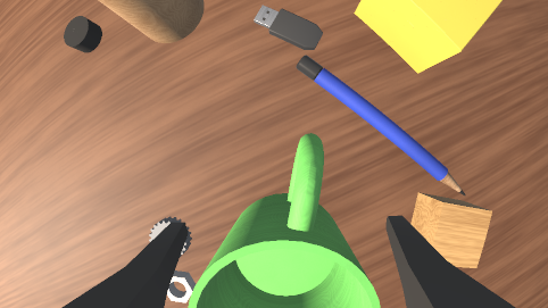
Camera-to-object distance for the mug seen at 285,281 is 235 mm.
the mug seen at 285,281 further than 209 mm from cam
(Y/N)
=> Y.
